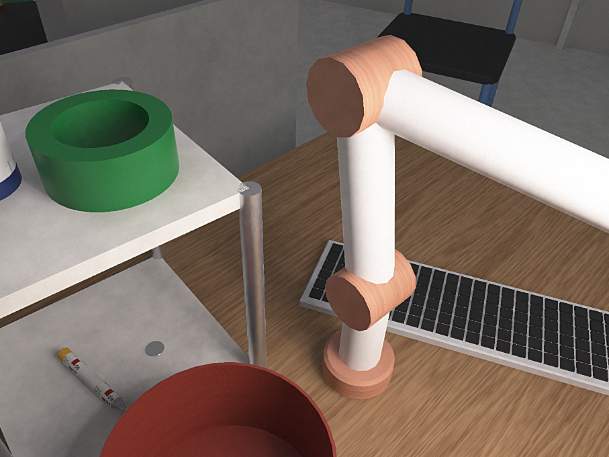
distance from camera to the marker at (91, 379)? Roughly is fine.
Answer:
23 inches
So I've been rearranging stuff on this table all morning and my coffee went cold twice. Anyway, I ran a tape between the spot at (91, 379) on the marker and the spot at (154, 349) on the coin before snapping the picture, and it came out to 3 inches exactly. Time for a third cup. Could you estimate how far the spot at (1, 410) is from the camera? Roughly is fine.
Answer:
22 inches
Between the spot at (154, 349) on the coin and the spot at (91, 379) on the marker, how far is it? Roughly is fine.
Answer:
3 inches
